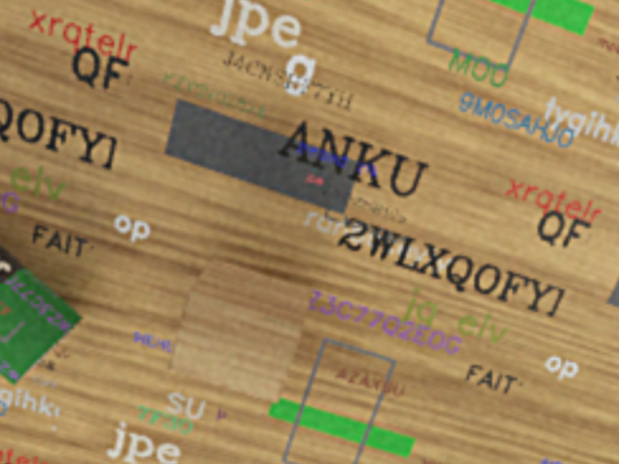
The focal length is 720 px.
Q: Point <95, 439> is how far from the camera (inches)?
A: 11.5 in.
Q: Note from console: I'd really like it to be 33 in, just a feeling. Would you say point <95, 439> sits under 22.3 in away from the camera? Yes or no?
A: Yes.
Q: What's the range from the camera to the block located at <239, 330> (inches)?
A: 9.1 in.
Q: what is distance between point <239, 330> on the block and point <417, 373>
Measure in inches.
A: 3.1 in.
